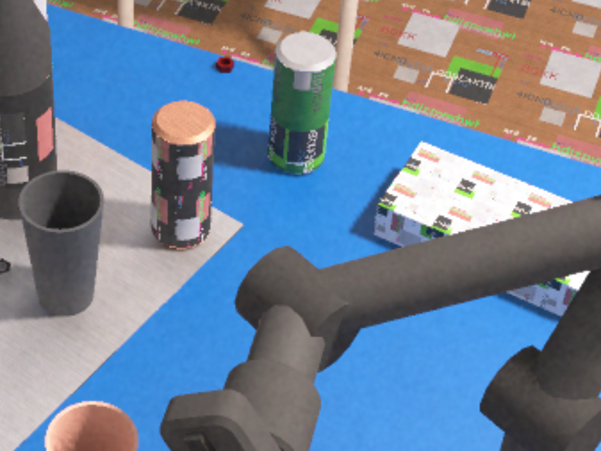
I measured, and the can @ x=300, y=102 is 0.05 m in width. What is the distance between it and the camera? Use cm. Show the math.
Actual size = 5.0 cm (from the question)
Edges: (271, 101), (328, 105)
Size in pixels = √((328 - 271)² + (105 - 101)²) = 57 px
Focal length ≈ 1480 px
Distance = focal length · actual size / size in pixels = 1480 · 5.0 / 57 = 129.8 cm
